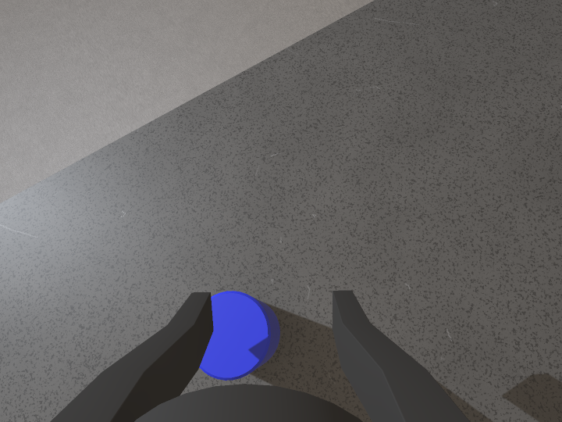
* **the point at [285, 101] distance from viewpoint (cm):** 30
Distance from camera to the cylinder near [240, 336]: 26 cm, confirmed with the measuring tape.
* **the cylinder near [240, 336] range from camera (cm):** 26
